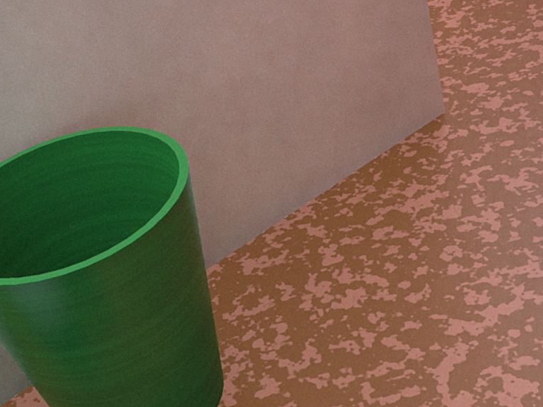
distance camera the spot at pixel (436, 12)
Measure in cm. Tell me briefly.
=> Maybe 58.6 cm.
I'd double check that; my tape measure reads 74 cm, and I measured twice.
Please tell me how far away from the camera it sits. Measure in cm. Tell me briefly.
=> 74 cm, going by the figure you gave.
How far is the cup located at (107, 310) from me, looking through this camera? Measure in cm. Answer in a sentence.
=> It's 39 cm away.
